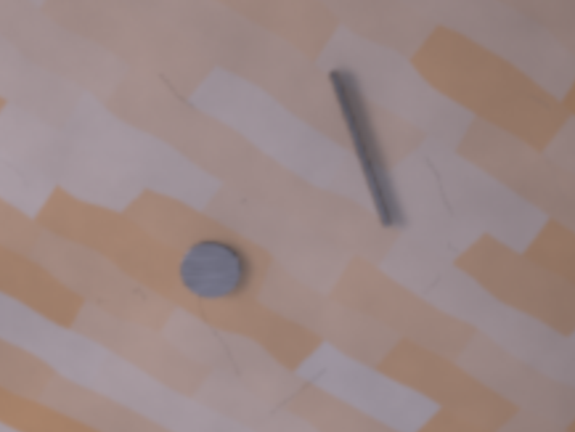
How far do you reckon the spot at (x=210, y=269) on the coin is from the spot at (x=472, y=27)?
4.7 in
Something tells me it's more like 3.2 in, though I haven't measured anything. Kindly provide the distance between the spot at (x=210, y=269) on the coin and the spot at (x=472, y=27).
Estimated: 4.7 in.
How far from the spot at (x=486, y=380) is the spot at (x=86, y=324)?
Close to 5.8 in.
